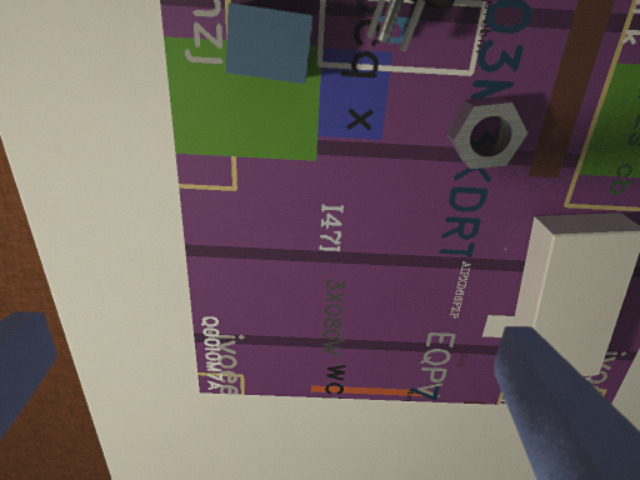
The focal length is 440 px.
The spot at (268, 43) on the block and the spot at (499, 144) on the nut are 10.3 cm apart.
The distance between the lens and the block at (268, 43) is 15.8 cm.
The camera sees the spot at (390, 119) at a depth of 18.8 cm.
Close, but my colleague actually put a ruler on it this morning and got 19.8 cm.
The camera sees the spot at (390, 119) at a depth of 19.8 cm.
